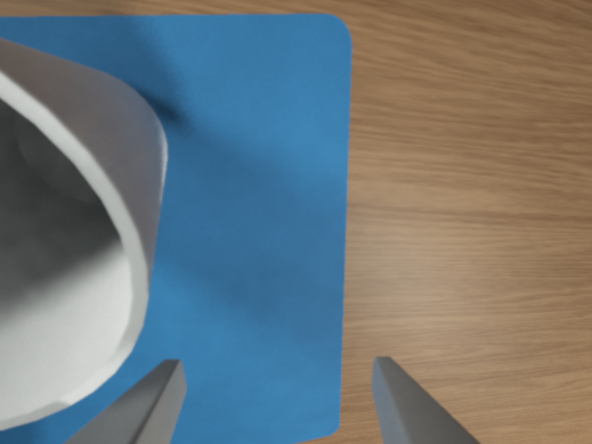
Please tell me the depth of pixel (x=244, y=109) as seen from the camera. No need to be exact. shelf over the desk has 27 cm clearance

The camera is 15 cm from pixel (x=244, y=109).

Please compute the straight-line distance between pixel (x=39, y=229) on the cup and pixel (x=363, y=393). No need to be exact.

My estimate is 25 cm.

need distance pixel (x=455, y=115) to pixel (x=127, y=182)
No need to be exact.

roughly 17 cm

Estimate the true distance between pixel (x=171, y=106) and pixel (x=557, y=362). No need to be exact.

That's roughly 38 cm.

